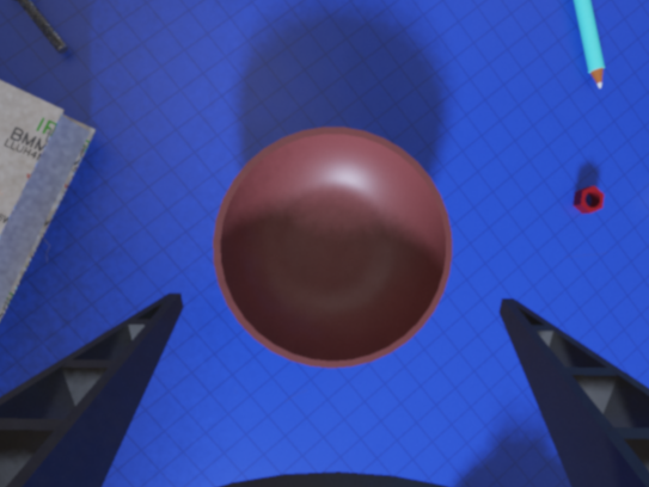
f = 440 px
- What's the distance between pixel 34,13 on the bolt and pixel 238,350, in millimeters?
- 176 mm
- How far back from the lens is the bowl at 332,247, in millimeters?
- 214 mm
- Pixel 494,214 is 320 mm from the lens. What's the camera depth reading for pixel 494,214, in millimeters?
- 320 mm
